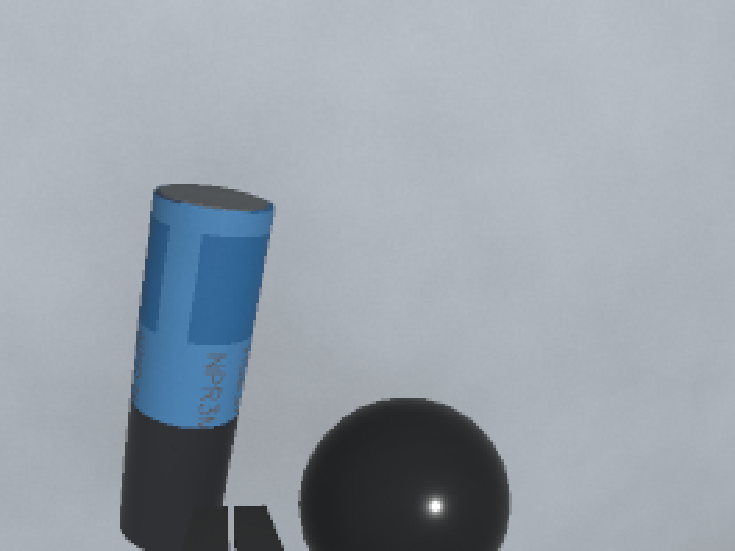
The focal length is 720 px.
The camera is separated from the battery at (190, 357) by 117 mm.
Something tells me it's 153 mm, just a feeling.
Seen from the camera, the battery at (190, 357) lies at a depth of 117 mm.
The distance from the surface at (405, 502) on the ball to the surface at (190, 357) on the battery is 44 mm.
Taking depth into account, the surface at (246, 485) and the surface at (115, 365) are 40 mm apart.
